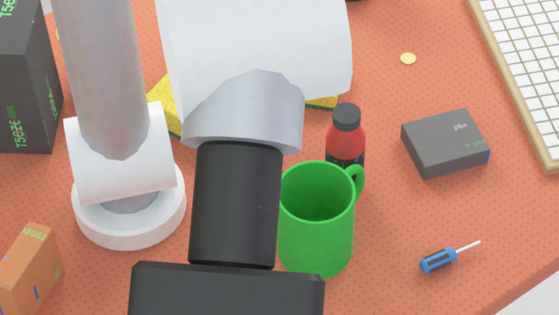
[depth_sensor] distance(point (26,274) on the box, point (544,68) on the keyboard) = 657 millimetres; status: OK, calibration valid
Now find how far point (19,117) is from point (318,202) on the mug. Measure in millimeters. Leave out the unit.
347
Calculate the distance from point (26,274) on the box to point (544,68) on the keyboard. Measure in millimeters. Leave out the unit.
657
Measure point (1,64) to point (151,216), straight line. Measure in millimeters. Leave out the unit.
225
